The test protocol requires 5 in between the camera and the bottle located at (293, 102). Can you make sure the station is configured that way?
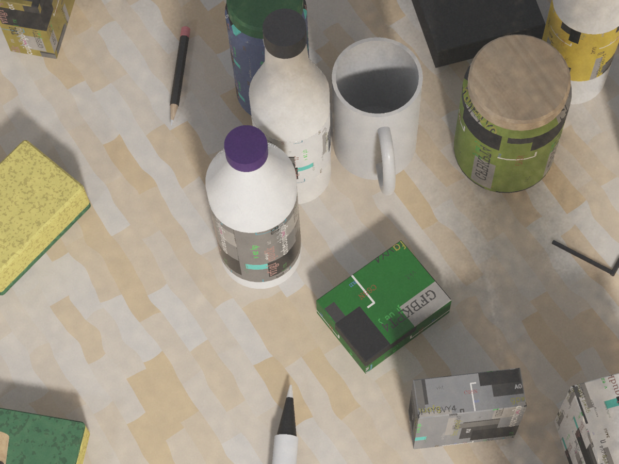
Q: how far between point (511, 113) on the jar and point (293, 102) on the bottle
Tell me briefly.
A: Looks like 6.5 in.
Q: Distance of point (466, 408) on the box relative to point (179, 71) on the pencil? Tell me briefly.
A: Around 15.7 in.
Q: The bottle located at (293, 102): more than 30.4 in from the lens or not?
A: yes
